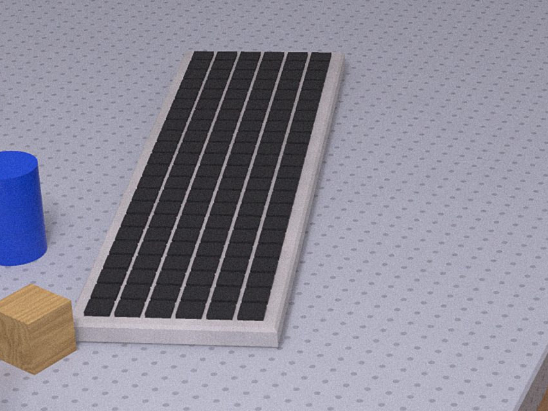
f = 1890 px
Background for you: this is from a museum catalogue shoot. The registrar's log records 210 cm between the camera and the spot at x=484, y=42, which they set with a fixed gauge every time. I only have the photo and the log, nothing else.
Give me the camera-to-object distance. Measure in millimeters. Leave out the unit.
2100

